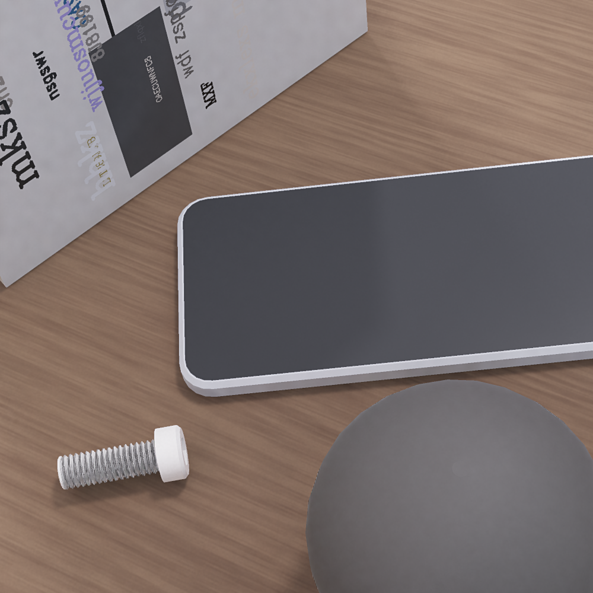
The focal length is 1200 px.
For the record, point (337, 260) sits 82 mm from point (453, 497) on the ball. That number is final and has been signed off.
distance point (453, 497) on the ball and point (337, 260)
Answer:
82 mm
